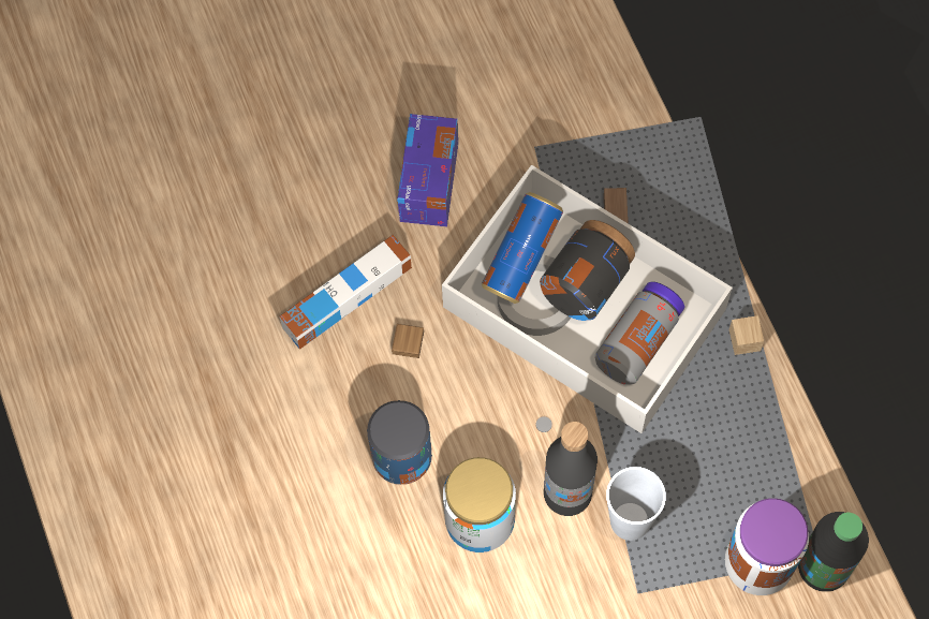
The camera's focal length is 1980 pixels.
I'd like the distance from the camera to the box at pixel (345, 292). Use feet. 8.2 feet
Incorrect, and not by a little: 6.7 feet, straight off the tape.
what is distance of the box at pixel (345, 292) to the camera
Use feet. 6.7 feet
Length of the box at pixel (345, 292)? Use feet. 0.5 feet
